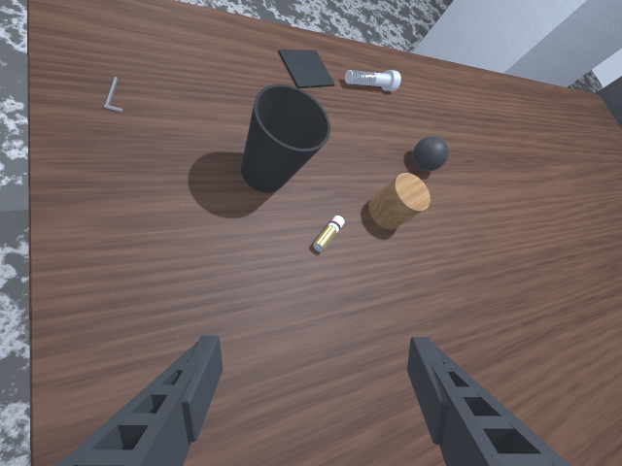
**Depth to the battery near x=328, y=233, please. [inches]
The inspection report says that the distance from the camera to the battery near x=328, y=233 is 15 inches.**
15 inches

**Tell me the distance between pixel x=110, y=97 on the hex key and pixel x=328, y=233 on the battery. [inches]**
10.8 inches

